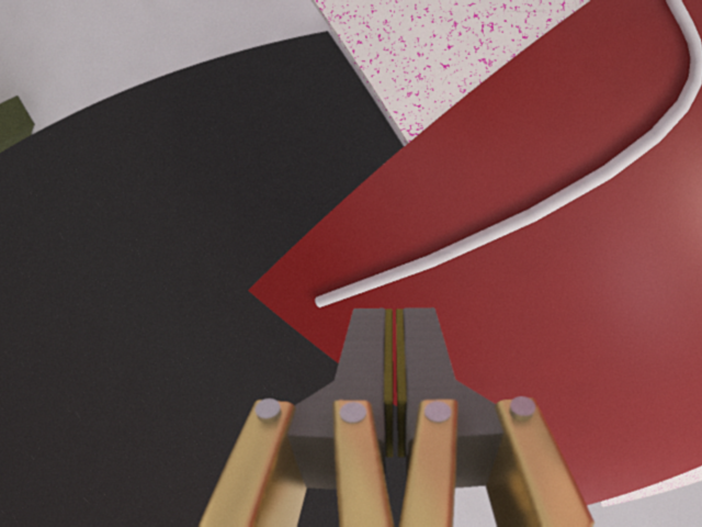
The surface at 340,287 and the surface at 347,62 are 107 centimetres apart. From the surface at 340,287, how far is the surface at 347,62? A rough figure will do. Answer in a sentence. It comes to 107 centimetres.
